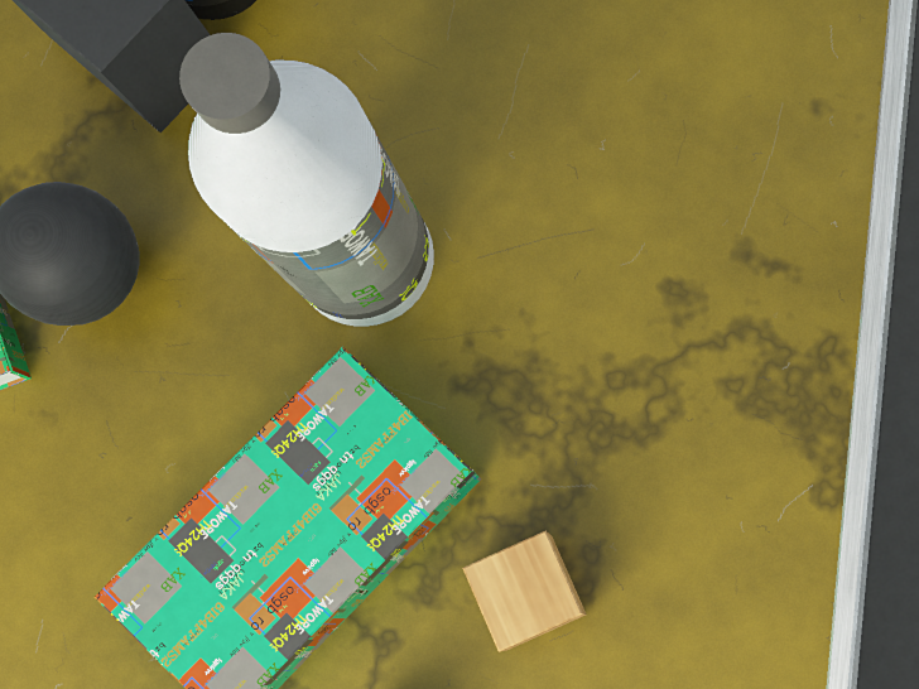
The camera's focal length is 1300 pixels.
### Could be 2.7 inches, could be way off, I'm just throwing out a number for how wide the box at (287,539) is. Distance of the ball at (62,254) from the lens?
22.8 inches.

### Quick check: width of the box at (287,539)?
3.5 inches.

